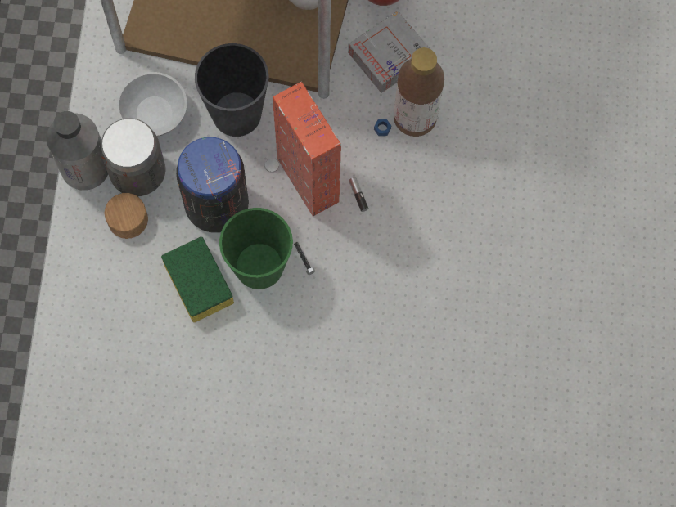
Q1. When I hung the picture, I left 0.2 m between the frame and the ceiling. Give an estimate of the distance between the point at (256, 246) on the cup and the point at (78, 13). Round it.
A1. Around 1.1 m.

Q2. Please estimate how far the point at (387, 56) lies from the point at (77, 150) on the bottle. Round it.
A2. Around 0.4 m.

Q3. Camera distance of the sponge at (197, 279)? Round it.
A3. Around 1.7 m.

